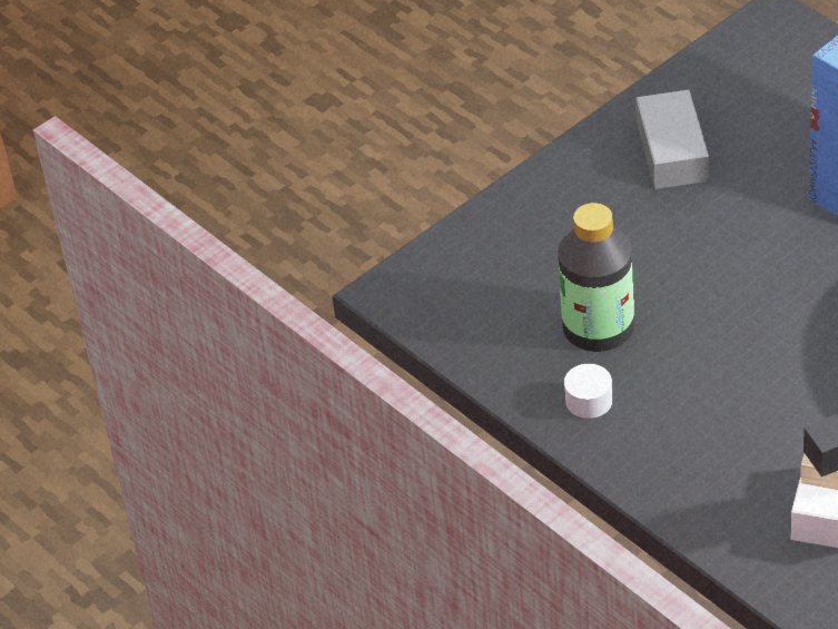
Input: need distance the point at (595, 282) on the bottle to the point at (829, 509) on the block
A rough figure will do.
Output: Roughly 0.3 metres in a straight line.
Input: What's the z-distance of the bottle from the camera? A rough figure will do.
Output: Depth: 2.2 metres.
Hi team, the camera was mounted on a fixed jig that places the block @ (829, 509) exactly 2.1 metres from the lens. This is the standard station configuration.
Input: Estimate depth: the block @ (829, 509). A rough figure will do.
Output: 2.1 metres.
